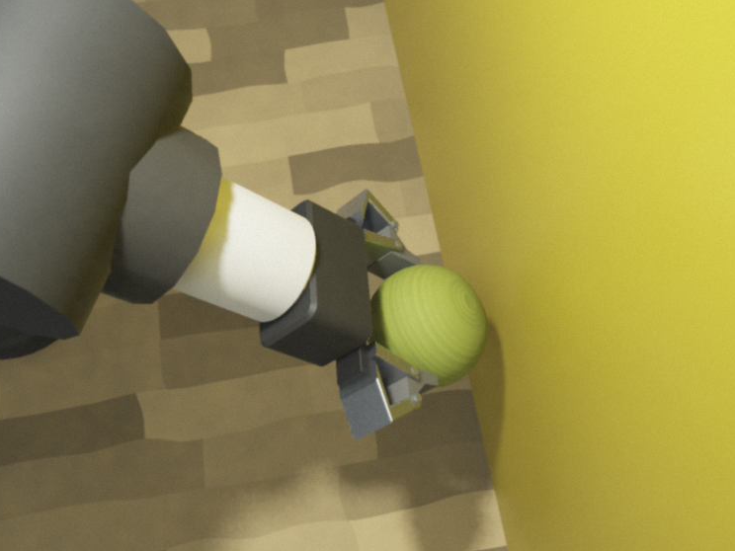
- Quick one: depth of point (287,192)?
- 67.3 cm.
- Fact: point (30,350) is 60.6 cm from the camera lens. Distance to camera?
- 60.6 cm.
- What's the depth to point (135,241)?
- 29.3 cm.
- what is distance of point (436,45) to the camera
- 52.1 cm.
